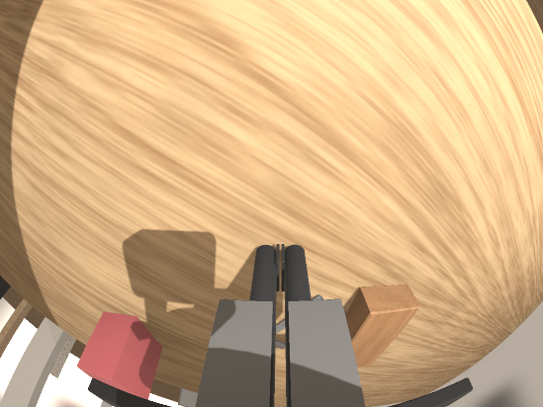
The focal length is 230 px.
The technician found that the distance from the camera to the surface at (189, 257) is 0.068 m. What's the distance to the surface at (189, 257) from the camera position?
0.068 m
